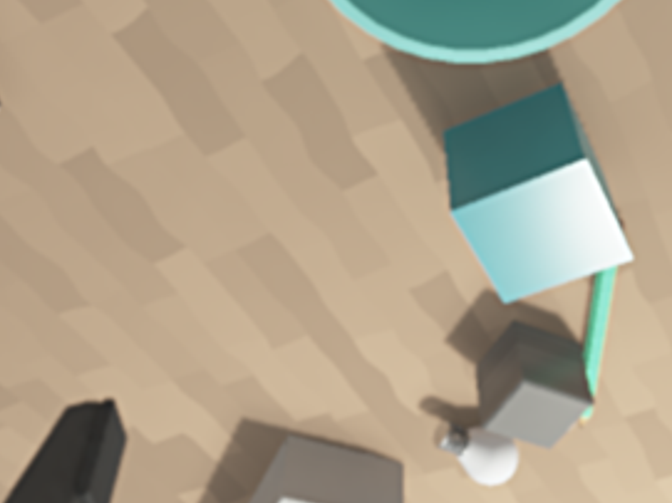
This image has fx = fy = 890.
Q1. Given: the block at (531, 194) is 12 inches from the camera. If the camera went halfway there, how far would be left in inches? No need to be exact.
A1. 6 inches

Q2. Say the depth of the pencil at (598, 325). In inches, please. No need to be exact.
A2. around 16 inches

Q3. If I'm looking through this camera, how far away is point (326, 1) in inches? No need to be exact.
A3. around 12 inches

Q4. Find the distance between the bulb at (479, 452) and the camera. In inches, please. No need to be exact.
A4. around 18 inches

